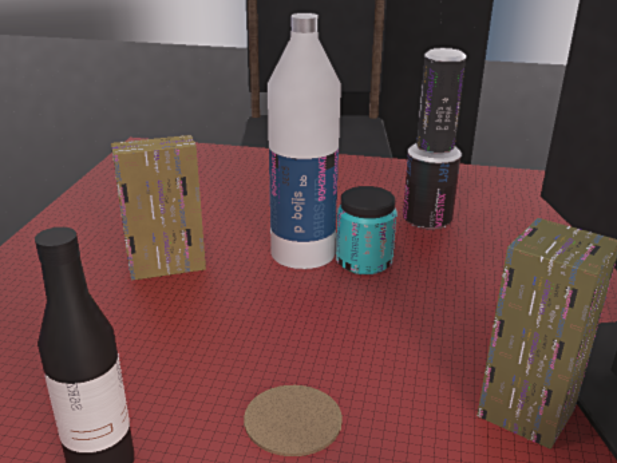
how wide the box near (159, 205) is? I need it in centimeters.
Approximately 9.7 centimetres
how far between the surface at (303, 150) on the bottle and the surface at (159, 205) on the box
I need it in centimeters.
Approximately 18.8 centimetres
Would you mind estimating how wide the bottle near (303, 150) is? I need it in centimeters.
Approximately 8.3 centimetres
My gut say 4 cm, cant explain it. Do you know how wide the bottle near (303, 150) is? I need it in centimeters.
Approximately 8.3 centimetres
